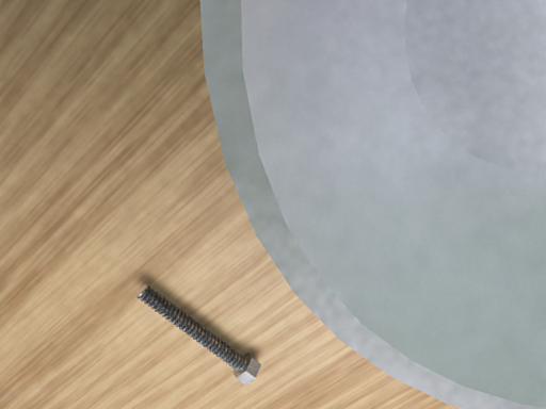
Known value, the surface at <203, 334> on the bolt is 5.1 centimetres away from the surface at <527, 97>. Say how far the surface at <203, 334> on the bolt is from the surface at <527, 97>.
5.1 centimetres.
